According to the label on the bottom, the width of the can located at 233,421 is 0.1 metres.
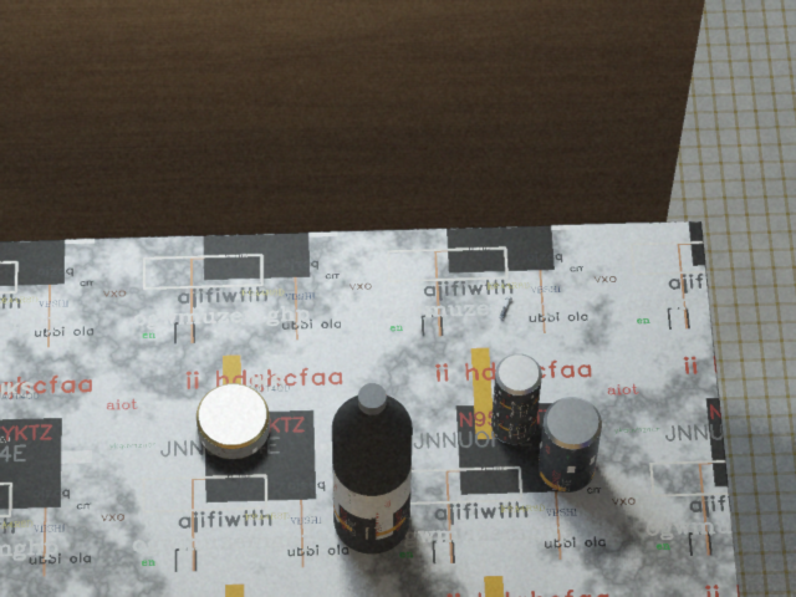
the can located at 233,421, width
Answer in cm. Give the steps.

Actual size ~ 10.0 cm (as stated)
No estimate is needed, so the answer is 10.0 cm.
